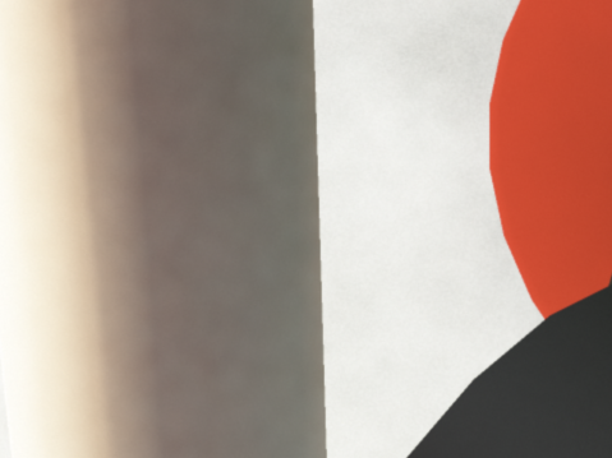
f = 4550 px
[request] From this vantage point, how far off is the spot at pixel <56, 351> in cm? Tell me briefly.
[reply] Seen from the camera, the spot at pixel <56, 351> lies at a depth of 91.8 cm.
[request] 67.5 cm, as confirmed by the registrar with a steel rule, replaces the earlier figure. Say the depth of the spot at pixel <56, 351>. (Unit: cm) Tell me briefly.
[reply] The spot at pixel <56, 351> has a depth from the camera of 67.5 cm.
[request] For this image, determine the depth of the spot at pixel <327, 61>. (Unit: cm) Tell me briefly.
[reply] The distance from the camera to the spot at pixel <327, 61> is 98.6 cm.
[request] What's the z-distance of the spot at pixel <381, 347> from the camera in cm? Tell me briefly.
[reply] Relative to the camera, the spot at pixel <381, 347> sits at a depth of 94.7 cm.
